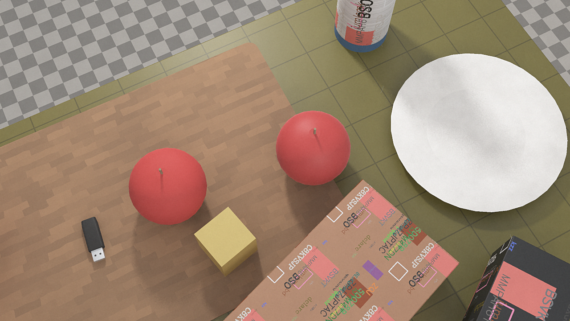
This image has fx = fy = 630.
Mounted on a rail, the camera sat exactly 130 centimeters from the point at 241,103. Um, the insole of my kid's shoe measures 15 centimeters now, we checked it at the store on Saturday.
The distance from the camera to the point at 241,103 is 130 centimeters.
